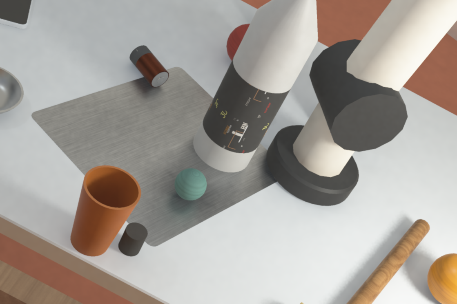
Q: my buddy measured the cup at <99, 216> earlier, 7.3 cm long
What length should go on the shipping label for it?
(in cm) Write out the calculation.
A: Physical span = 7.3 cm (your figure)
No estimate is needed, so the answer is 7.3 cm.
